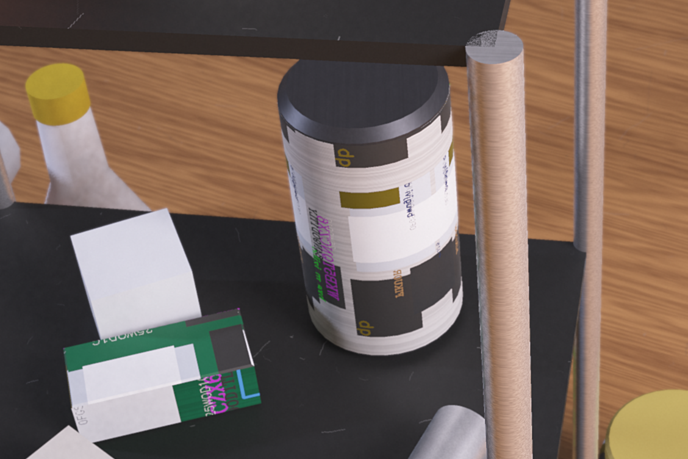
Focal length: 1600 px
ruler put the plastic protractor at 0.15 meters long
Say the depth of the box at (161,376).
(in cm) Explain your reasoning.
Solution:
True size: about 7.4 cm
Endpoints: (70, 397), (250, 355)
Apparent size = sqrt((250 - 70)^2 + (397 - 355)^2) = 185 px
Distance from the camera = focal length * true size / apparent size = 1600 * 7.4 / 185 = 64.0 cm
